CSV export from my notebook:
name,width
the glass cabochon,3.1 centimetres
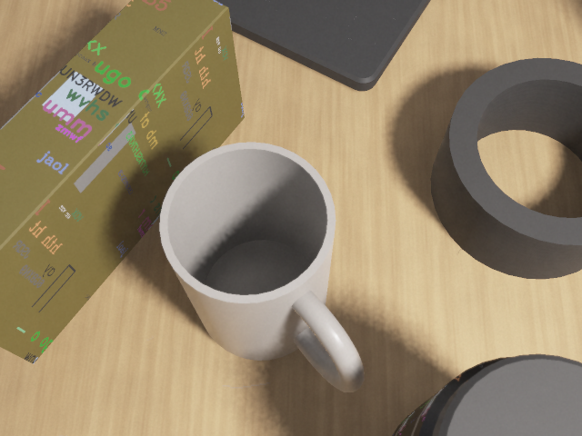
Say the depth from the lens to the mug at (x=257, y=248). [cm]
approximately 33.6 centimetres

